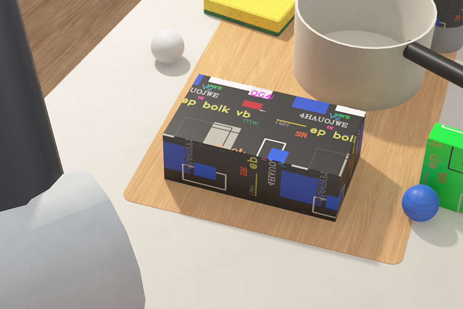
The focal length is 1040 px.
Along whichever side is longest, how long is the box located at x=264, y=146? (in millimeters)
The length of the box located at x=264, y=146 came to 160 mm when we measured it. 160
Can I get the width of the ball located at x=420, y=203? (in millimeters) 30
